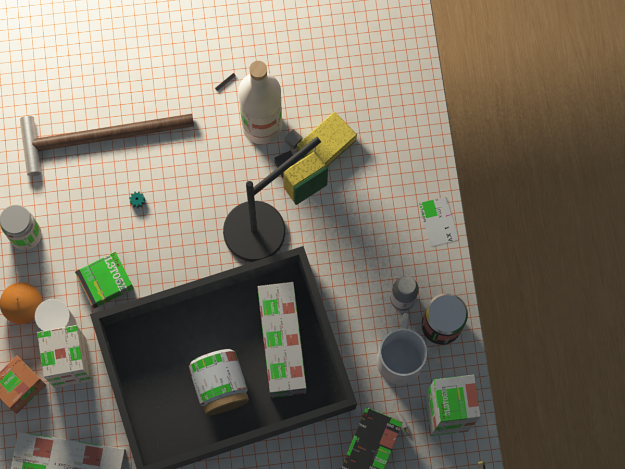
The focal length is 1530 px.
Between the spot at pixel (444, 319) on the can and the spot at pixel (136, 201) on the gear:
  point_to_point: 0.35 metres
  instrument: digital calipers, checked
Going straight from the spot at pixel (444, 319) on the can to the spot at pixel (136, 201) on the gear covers 0.35 metres.
